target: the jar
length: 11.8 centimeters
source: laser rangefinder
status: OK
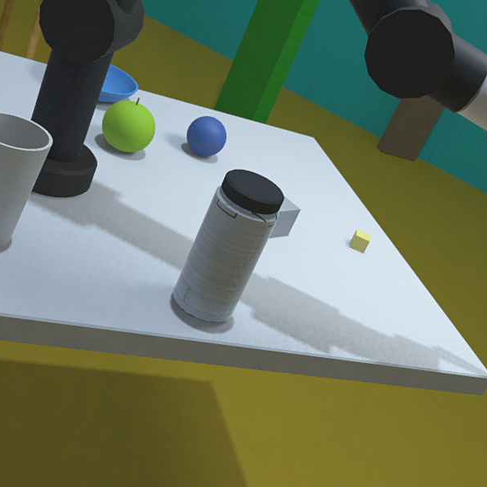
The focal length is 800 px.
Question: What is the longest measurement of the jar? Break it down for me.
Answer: Physical span ≈ 11.8 cm (given)
Answer: 11.8 cm
